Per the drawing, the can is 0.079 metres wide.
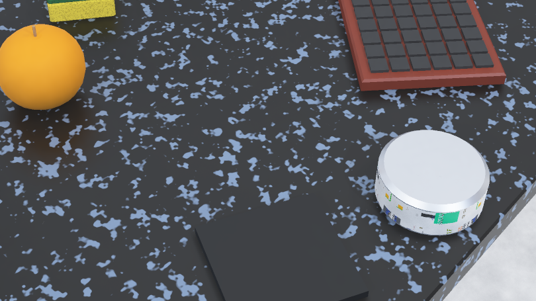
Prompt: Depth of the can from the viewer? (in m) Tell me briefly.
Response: The z-distance from the camera to the can is 0.662 metres.

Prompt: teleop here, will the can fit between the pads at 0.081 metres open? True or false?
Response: true

